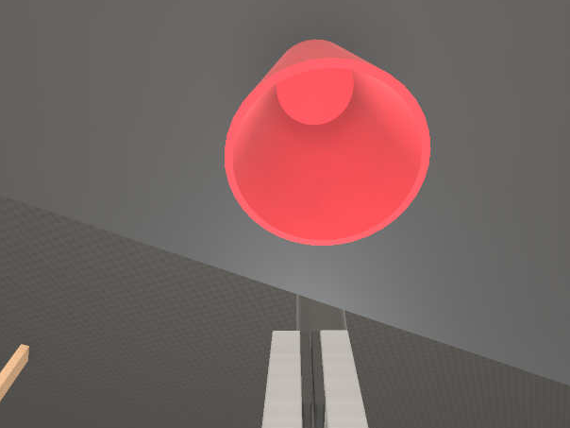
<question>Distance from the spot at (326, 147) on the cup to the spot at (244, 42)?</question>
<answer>8 cm</answer>
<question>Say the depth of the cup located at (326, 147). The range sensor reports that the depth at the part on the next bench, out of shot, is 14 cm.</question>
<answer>22 cm</answer>
